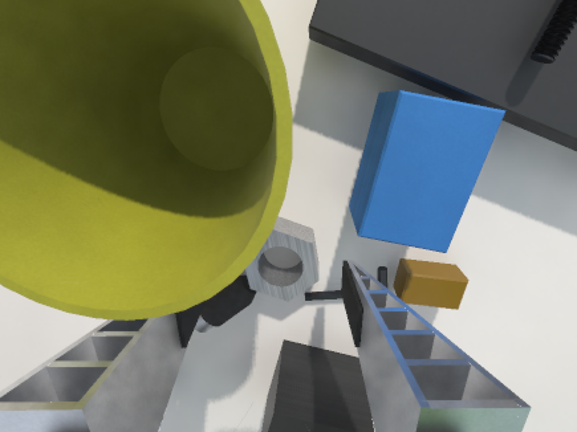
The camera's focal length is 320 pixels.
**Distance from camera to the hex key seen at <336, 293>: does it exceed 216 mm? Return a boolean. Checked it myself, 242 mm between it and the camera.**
true

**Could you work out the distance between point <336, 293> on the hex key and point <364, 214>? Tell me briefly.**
Straight line: 96 mm.

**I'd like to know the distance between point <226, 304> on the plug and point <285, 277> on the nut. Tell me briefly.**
Straight line: 48 mm.

